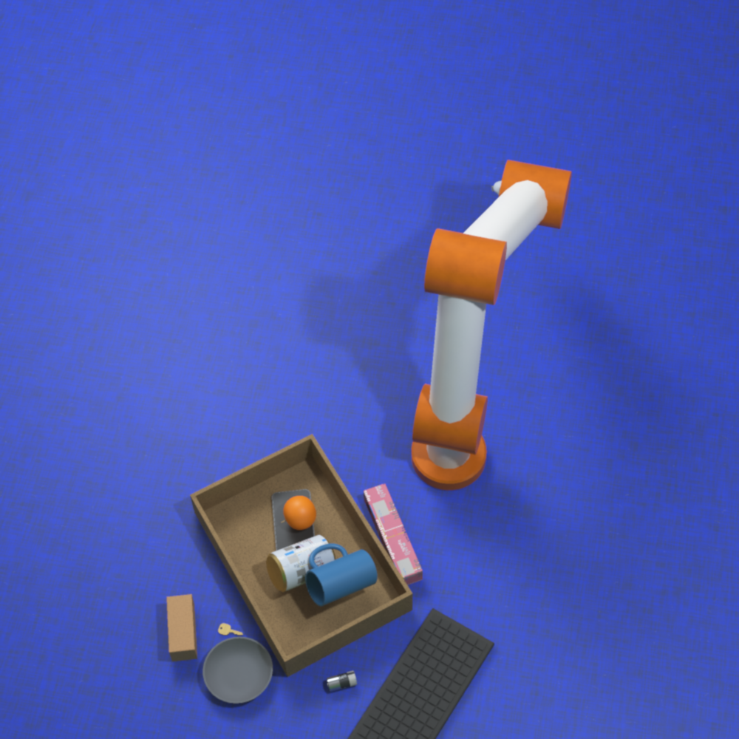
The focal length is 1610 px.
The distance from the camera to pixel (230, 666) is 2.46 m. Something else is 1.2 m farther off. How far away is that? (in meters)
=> 3.66 m
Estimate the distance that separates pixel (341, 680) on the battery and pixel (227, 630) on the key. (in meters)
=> 0.2 m
